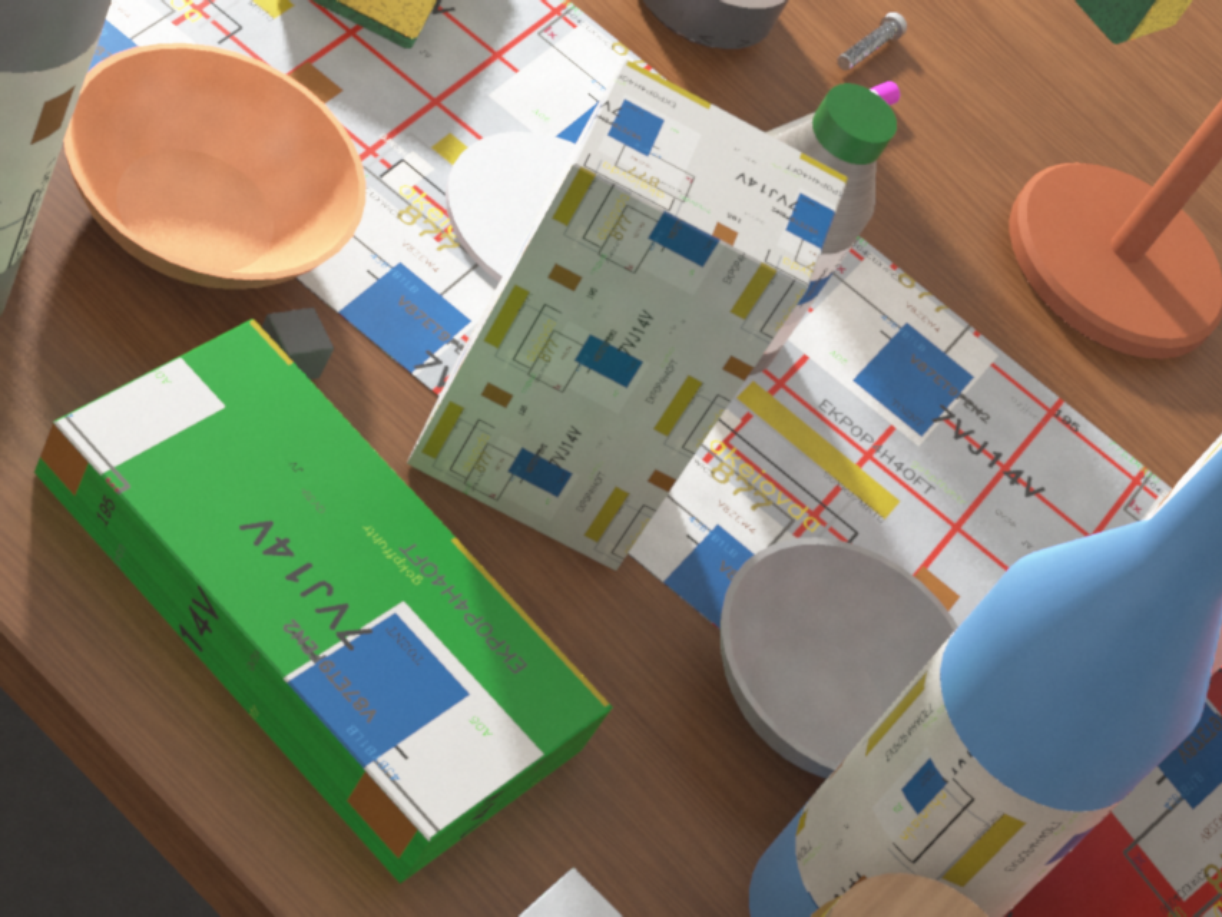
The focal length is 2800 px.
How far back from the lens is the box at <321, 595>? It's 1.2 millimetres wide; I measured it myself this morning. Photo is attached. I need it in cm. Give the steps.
1.2 millimetres can't be right, so I'll go by the picture.
Real size ≈ 9.9 cm
Edges: (216, 675), (416, 497)
Apparent size = √((416 - 216)² + (675 - 497)²) = 268 px
Distance from the camera = focal length · real size / apparent size = 2800 · 9.9 / 268 = 103.4 cm
